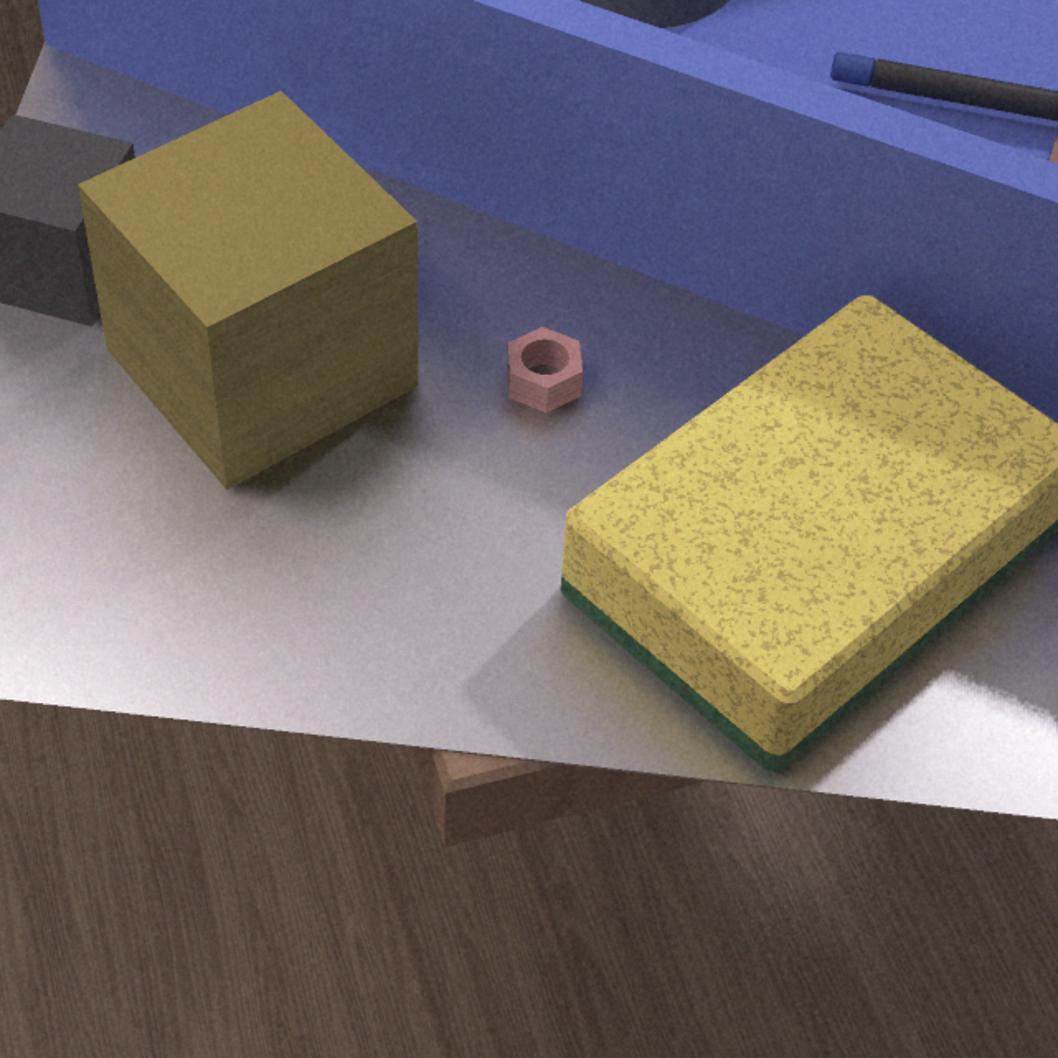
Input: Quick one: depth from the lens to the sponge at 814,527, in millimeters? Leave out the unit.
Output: 491
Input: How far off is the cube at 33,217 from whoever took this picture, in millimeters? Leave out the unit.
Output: 554
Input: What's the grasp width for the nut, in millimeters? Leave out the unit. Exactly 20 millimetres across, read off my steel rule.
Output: 20
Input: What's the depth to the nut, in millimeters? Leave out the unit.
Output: 574
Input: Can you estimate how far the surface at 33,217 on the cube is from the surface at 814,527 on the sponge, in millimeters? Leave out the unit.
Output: 224
